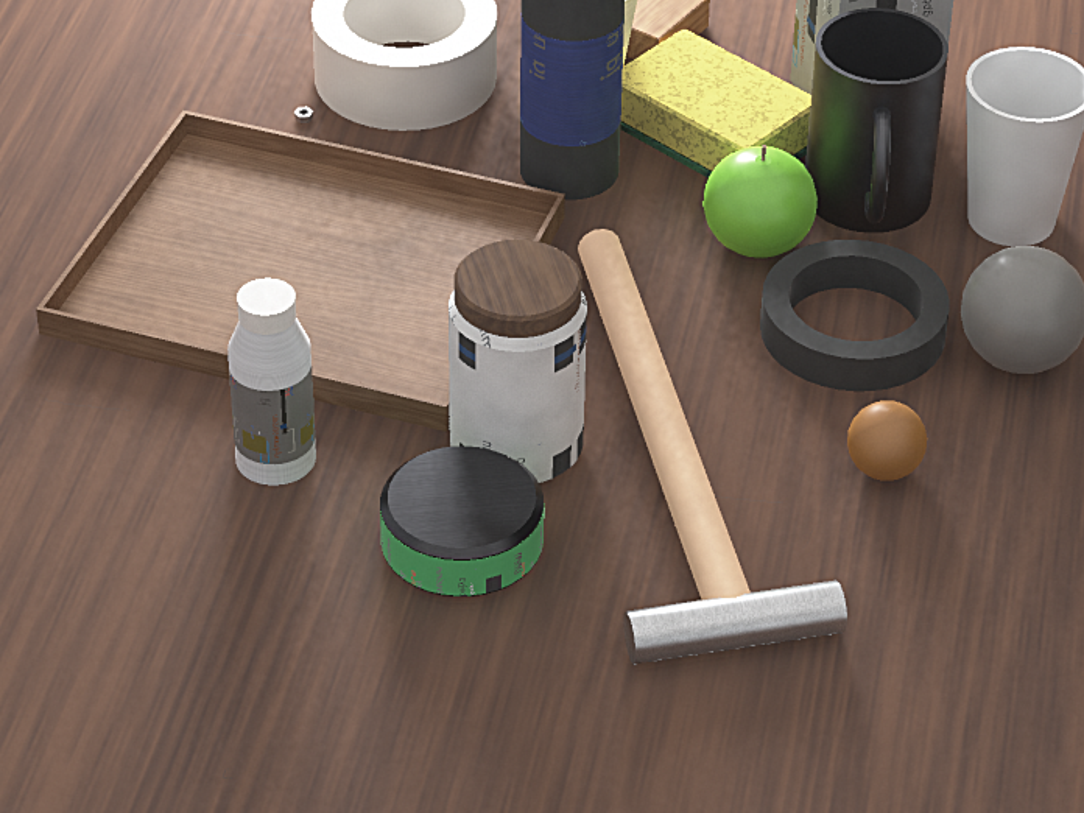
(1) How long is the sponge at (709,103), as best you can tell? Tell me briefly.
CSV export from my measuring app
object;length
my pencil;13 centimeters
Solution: The overall length of the sponge at (709,103) works out to 12 centimeters.
